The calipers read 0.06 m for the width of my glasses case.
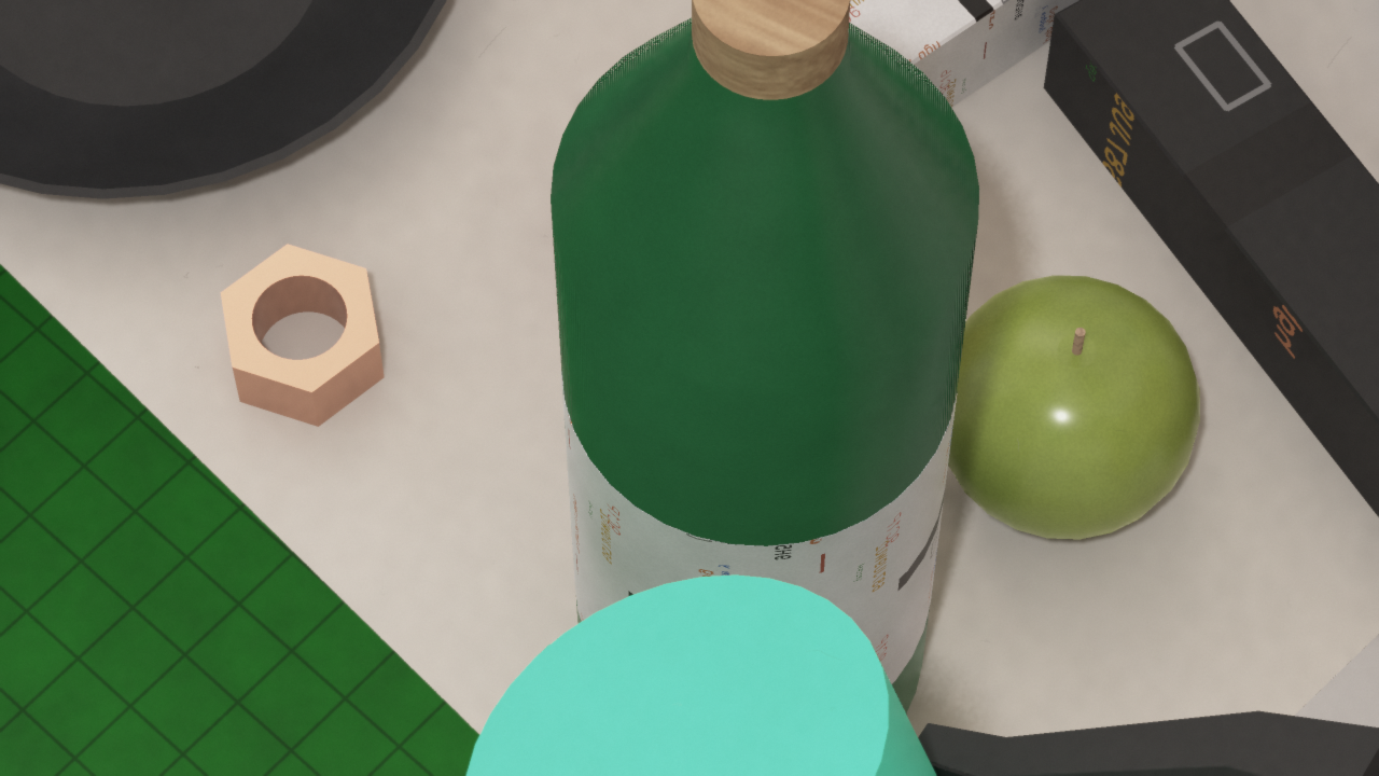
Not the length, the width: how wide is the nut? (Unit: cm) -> 3.8
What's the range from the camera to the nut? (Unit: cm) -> 108.1
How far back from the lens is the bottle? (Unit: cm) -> 81
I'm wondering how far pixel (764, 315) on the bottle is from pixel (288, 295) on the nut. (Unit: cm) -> 29.6
